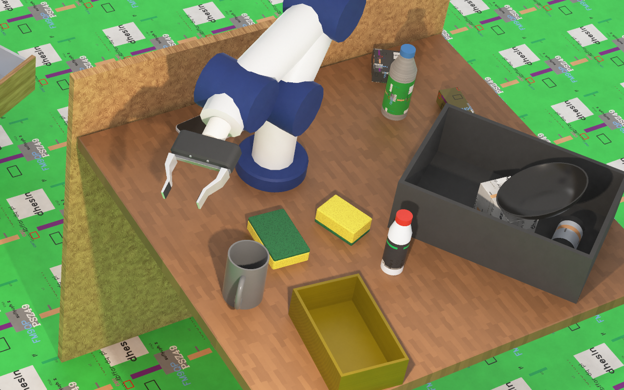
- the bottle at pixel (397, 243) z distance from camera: 9.7 feet
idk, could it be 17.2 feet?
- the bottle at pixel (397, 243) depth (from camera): 9.7 feet
